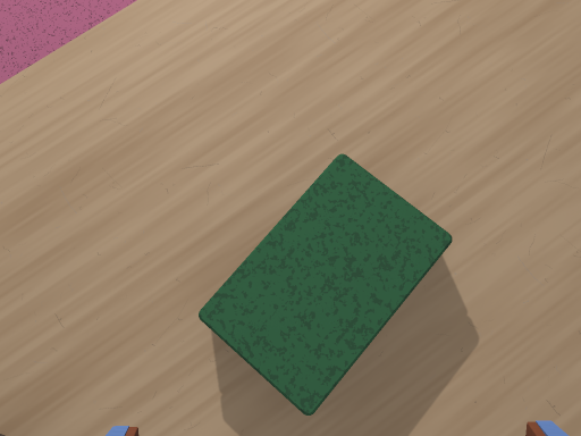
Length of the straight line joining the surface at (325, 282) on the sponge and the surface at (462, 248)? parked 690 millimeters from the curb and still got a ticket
Around 73 millimeters.
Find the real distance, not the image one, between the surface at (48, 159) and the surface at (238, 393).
154 millimeters or so.
